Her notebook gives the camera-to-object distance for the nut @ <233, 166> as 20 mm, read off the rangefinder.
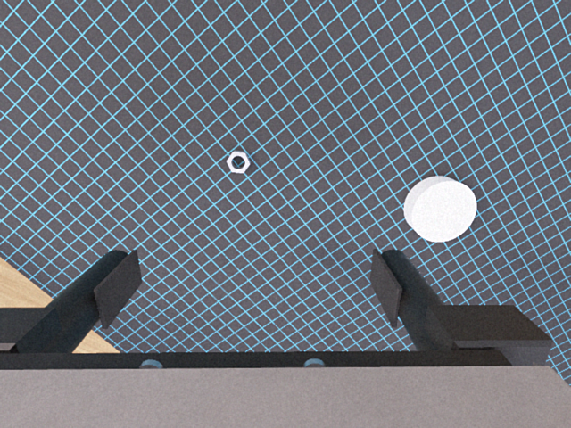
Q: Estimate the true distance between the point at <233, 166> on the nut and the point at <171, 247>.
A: 7.7 cm
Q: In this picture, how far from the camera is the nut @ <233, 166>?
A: That 20 mm doesn't fit this picture. I'd estimate 20.5 cm.
